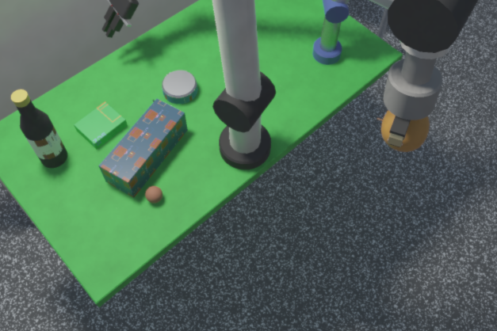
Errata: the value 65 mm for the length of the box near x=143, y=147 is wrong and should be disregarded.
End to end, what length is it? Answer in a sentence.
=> It comes to about 216 mm.
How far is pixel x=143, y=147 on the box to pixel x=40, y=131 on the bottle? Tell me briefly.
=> Close to 210 mm.
